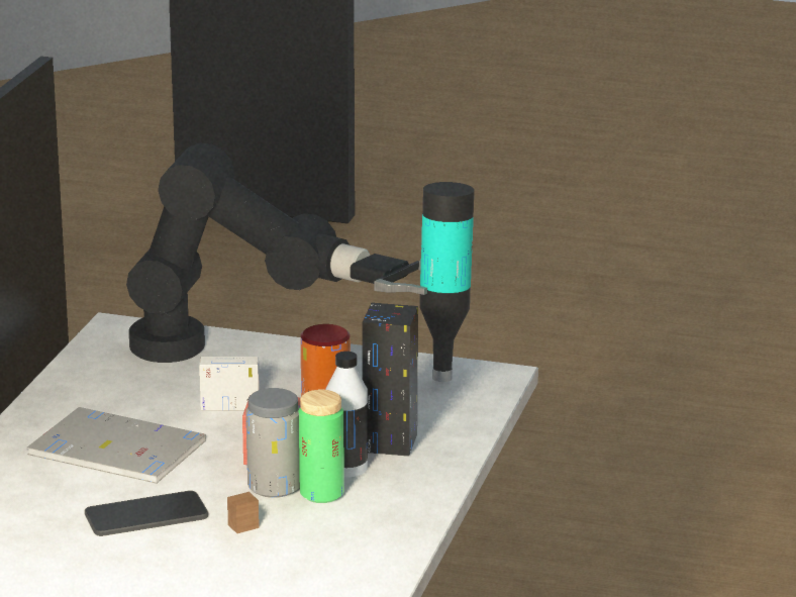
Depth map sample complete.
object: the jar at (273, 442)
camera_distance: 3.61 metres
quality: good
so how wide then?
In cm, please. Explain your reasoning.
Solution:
Distance = 361.0 cm (your figure)
Edge pixels: (247, 443), (298, 442)
Size in the image = sqrt((298 - 247)**2 + (443 - 442)**2) = 51 px
Focal length ~ 2600 px
True size = distance * size in the image / focal length = 361.0 * 51 / 2600 = 7.1 cm
